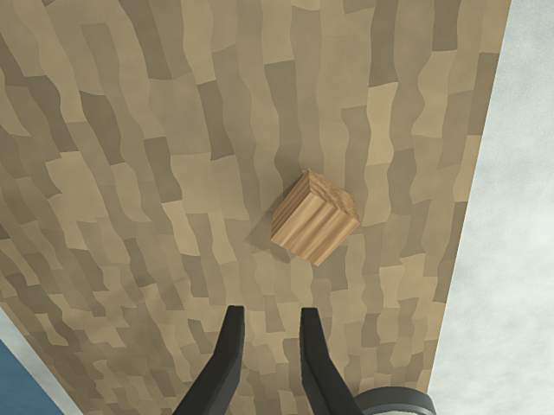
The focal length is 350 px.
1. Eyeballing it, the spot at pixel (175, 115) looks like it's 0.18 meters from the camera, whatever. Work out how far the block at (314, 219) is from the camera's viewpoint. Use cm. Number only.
20.3
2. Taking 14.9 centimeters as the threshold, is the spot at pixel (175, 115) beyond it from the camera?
yes
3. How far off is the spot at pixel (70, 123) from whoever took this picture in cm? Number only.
21
